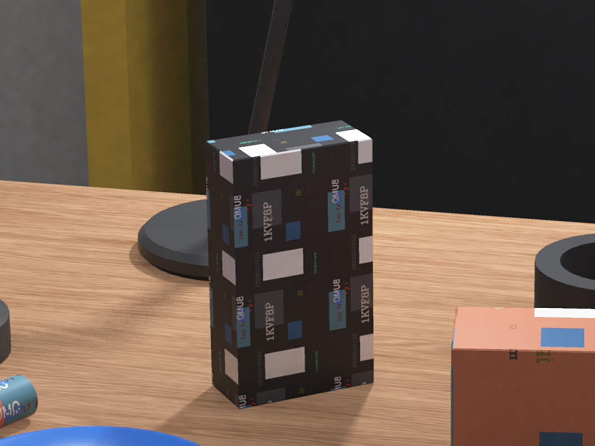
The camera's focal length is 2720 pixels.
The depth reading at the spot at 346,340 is 1.64 m.
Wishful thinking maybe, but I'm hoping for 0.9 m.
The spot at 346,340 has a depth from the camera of 1.64 m.
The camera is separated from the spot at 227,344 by 1.62 m.
